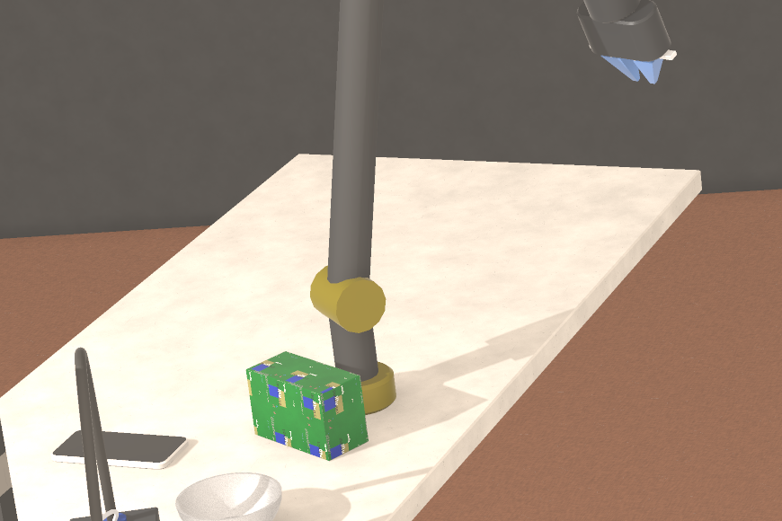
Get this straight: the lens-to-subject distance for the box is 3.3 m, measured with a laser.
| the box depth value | 3.3 m |
